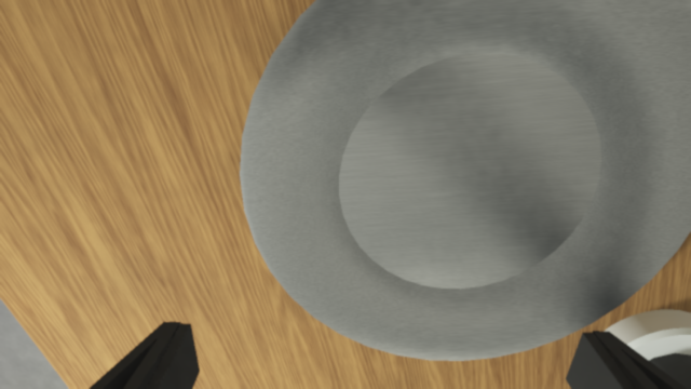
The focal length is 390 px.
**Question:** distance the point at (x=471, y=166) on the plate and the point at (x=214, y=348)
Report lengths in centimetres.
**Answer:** 23.1 centimeters.

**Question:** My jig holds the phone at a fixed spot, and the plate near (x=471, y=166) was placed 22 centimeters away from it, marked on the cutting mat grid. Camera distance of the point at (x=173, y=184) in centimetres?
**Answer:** 23.5 centimeters.

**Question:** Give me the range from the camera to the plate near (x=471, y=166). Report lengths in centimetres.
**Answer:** 22 centimeters.

